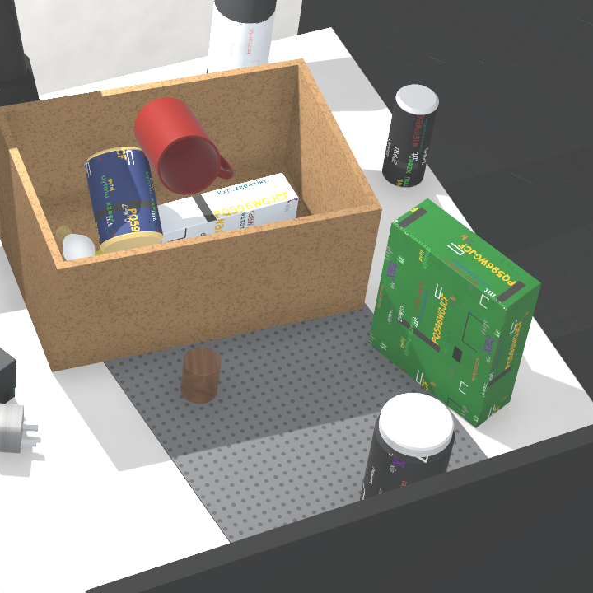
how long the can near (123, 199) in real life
0.12 m
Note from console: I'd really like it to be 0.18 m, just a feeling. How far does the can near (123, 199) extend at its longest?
0.12 m
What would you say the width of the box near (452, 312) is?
0.19 m
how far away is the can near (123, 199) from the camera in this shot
2.79 m
